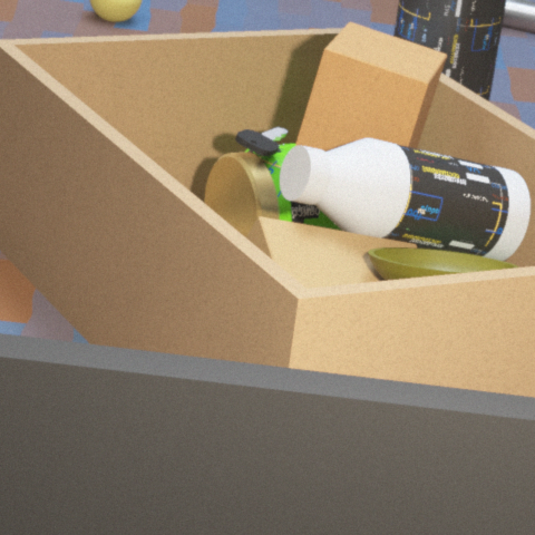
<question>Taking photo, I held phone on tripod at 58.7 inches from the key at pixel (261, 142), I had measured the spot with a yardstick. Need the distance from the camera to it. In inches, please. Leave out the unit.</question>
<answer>58.7</answer>
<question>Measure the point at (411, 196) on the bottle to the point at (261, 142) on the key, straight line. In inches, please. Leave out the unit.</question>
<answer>6.5</answer>
